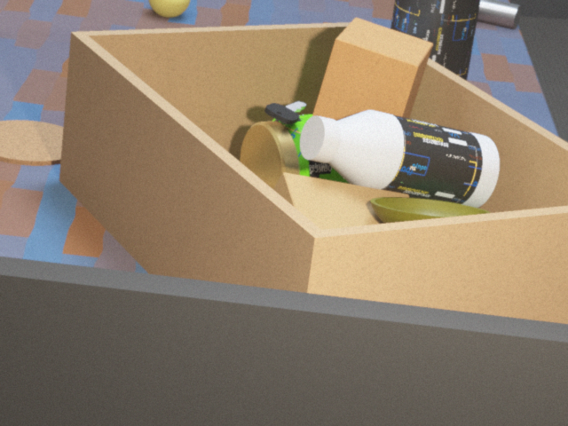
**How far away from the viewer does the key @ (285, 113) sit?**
1311 mm

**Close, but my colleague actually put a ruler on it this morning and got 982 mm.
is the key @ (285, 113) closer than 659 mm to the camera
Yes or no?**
No

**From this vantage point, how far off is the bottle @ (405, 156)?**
897 mm

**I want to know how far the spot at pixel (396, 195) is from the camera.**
909 mm

